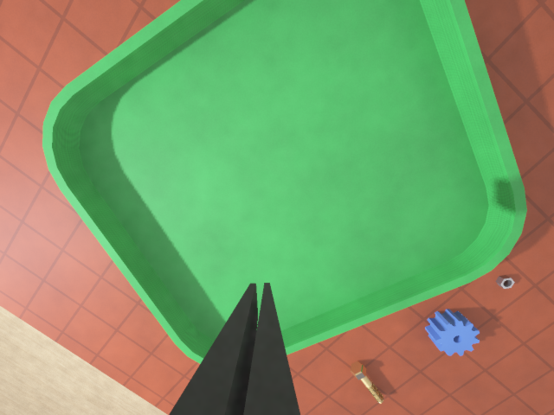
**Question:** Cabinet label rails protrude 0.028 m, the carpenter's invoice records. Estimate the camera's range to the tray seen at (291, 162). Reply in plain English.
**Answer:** Seen from the camera, the tray seen at (291, 162) lies at a depth of 0.176 m.

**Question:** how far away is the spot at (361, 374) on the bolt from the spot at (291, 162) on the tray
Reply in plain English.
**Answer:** From the spot at (291, 162) on the tray to the spot at (361, 374) on the bolt it is 0.209 m.

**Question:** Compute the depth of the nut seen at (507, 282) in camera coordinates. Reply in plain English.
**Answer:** Measured from the camera, the nut seen at (507, 282) is 0.191 m away.

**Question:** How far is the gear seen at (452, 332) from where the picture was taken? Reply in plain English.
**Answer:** The range from the camera to the gear seen at (452, 332) is 0.19 m.

